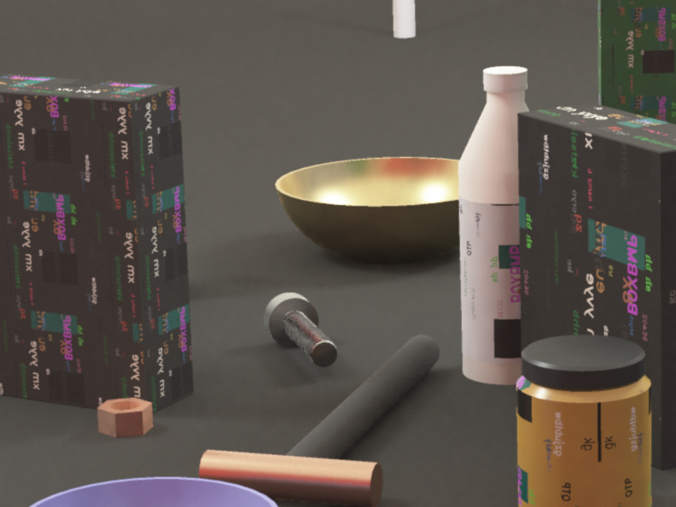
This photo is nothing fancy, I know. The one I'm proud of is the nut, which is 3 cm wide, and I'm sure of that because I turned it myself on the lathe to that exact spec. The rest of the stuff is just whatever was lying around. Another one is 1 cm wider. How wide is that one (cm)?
4 cm
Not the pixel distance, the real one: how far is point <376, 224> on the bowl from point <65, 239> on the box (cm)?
Roughly 34 cm
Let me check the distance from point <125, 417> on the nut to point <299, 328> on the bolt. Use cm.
Roughly 17 cm
